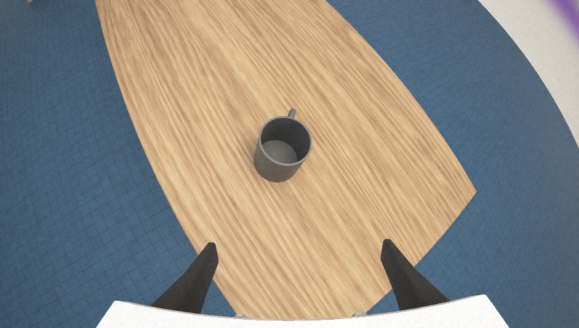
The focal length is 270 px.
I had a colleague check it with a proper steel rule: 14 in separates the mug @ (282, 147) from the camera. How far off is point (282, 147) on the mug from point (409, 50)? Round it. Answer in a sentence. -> It comes to 55 in.
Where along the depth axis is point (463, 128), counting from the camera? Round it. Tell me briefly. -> 50 in.
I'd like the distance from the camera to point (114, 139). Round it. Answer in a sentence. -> That's 34 in.
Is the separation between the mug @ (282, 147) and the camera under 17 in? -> yes
